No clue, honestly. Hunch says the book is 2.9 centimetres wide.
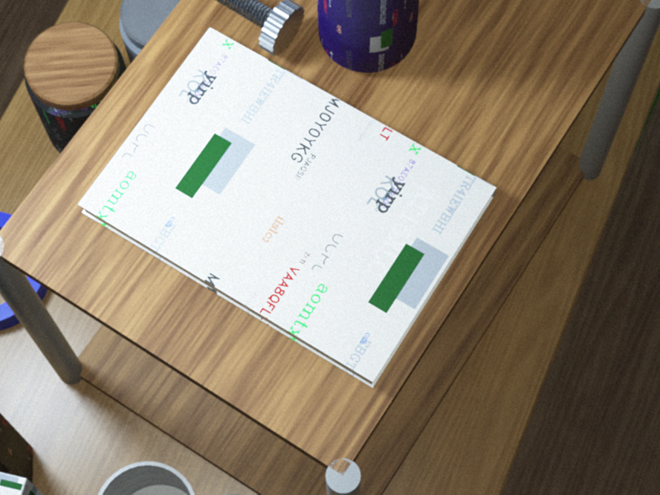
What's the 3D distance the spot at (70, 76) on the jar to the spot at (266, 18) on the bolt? 28.1 centimetres.
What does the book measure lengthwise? 22.7 centimetres.
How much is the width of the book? 15.5 centimetres.
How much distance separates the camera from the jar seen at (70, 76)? 120.7 centimetres.
